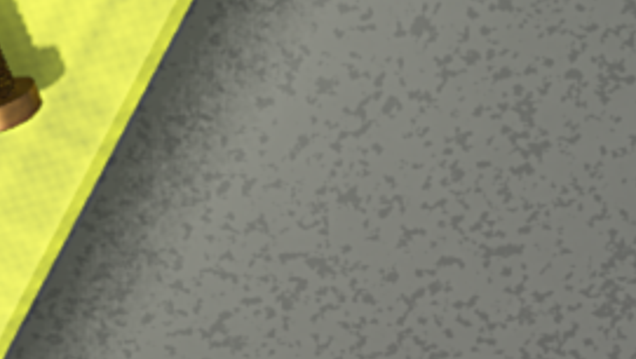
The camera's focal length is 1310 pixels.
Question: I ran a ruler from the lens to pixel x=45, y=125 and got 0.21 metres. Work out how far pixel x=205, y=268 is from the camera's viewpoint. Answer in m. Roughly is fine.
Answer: 1.26 metres

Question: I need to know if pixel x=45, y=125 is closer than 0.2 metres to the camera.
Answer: No

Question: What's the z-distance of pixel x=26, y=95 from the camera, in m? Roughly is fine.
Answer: 0.2 metres

